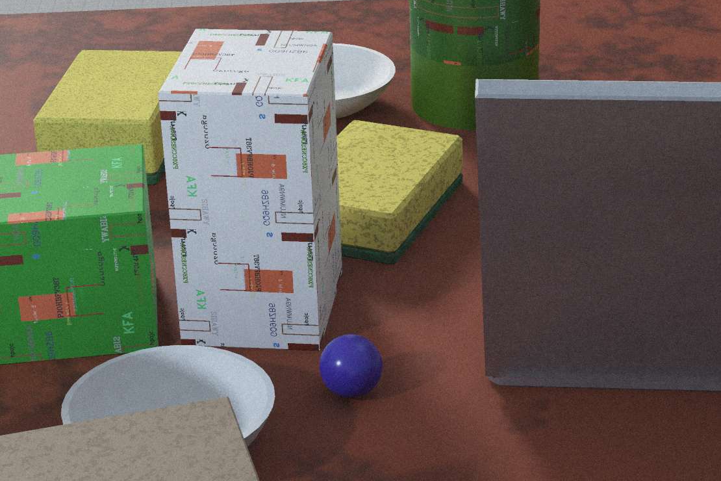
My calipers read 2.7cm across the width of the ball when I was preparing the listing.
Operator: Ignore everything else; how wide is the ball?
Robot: 2.7cm
